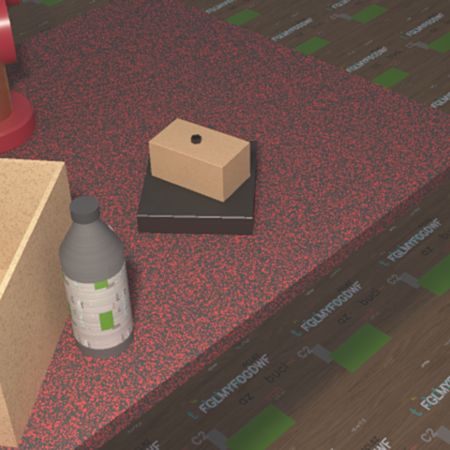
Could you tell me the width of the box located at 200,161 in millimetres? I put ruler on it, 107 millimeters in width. 107
